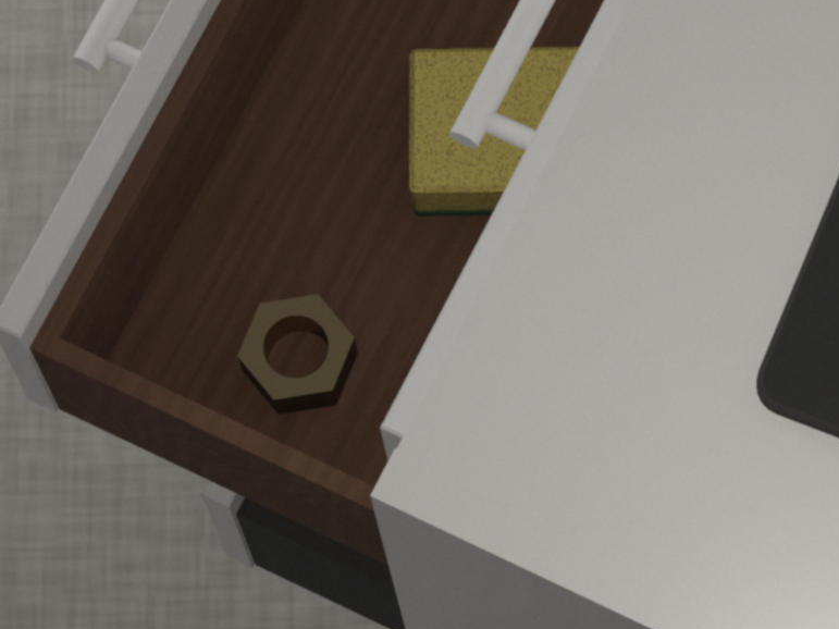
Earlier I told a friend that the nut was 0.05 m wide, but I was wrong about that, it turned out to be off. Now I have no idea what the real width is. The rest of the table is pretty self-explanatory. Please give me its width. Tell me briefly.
Roughly 0.04 m.

